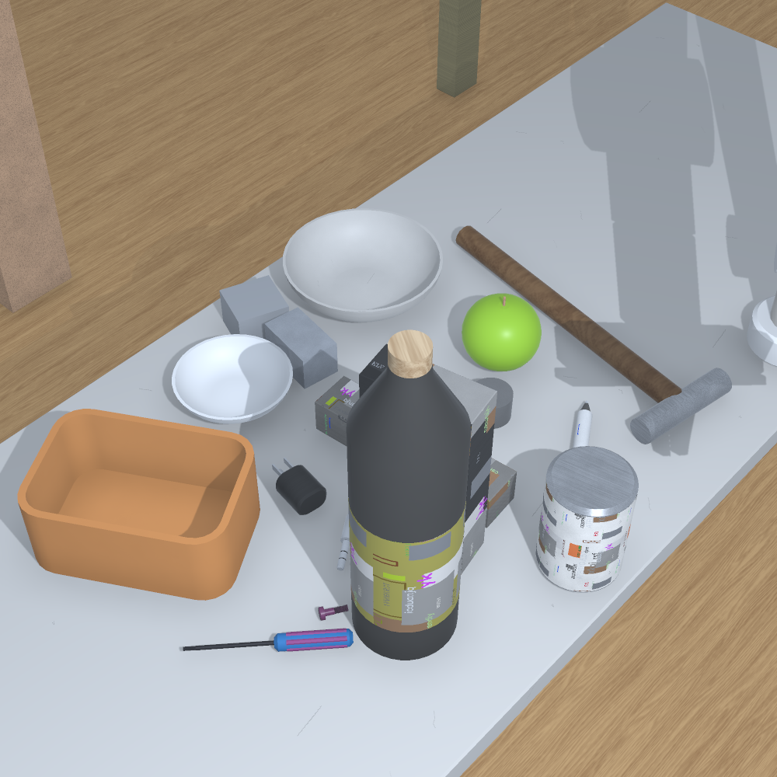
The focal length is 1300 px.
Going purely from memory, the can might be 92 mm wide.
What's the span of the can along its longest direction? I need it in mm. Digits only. 126
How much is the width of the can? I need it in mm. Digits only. 72
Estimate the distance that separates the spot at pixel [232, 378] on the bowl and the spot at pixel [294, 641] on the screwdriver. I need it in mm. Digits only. 317
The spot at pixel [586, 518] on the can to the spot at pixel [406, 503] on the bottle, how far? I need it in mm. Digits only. 185
